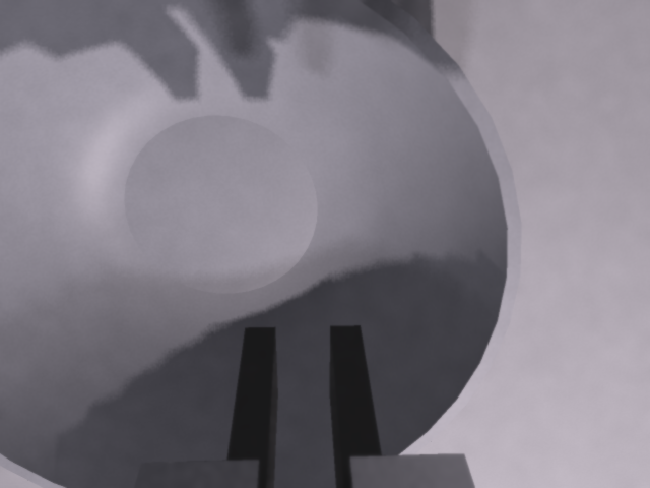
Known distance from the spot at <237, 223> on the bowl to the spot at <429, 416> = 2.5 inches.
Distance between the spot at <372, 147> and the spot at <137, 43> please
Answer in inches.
Straight line: 2.1 inches.

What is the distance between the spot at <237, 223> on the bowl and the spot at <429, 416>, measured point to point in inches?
Based on your figure, 2.5 inches.

